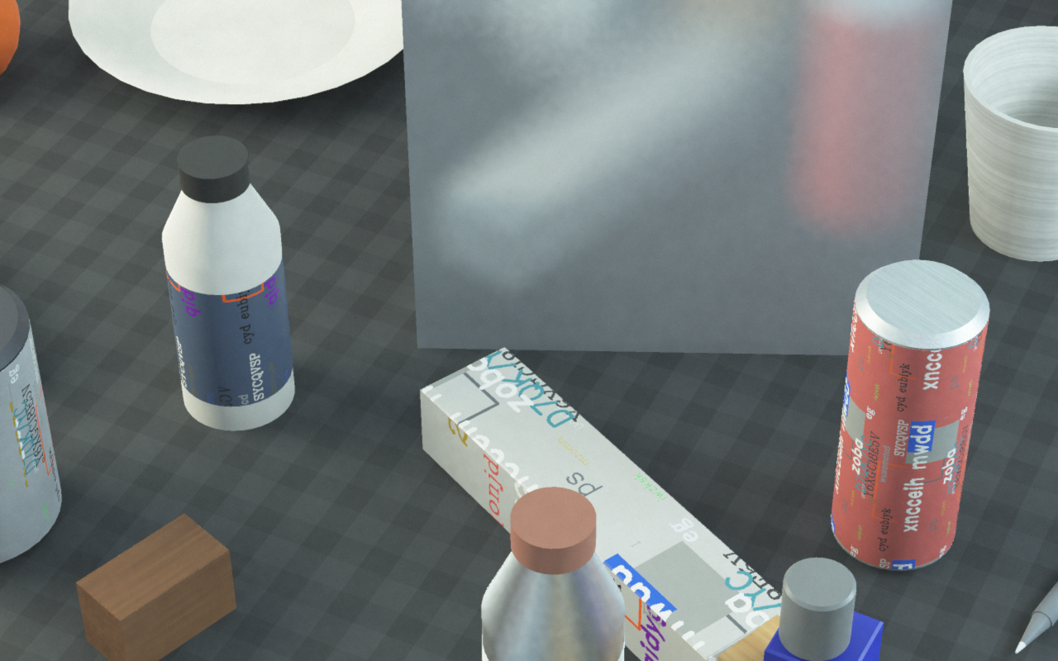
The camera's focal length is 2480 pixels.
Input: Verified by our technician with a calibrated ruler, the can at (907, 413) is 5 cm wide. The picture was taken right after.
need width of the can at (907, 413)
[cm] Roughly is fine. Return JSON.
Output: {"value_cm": 5}
